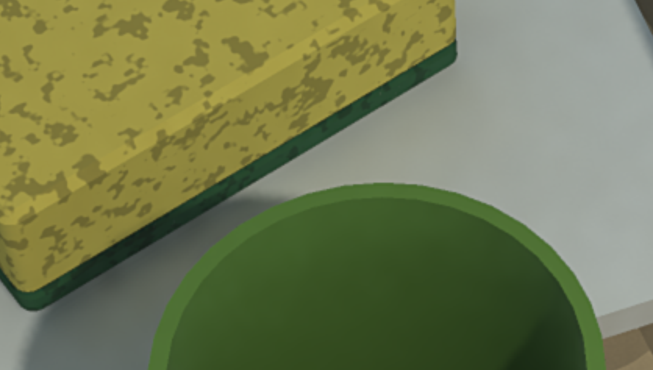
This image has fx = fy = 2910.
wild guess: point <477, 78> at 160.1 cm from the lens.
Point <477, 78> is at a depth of 59.2 cm.
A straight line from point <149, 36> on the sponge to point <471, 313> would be 9.7 cm long.
